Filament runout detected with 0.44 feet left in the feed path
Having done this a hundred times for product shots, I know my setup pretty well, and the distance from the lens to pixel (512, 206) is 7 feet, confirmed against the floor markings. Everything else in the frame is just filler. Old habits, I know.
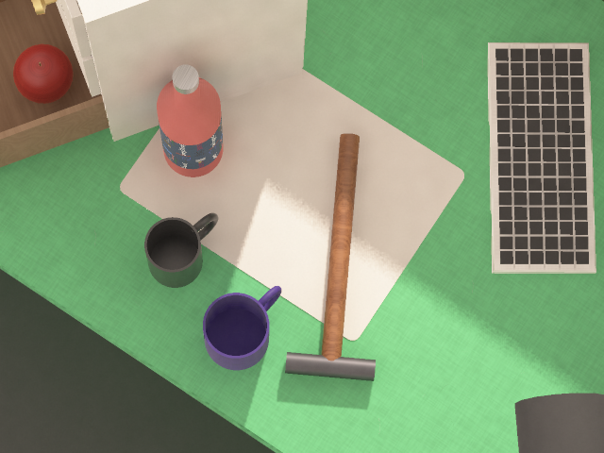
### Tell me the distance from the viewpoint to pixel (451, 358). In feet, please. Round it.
7

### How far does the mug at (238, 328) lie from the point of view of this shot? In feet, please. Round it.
7

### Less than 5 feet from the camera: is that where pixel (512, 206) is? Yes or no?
no

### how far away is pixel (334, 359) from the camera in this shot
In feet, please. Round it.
7

